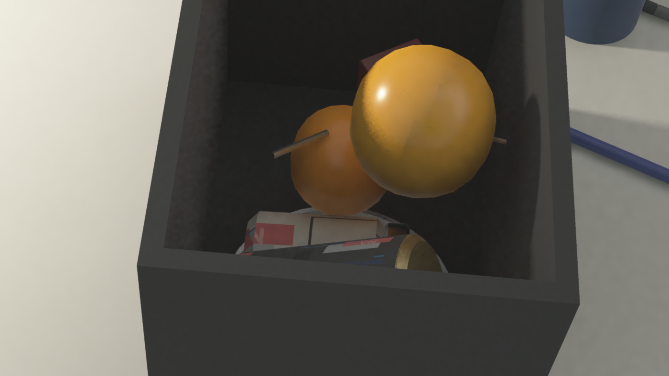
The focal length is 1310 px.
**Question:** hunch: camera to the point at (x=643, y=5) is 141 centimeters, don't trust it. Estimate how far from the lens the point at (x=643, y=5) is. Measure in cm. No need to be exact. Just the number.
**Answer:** 99

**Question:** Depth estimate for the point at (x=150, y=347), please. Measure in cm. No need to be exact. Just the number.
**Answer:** 65

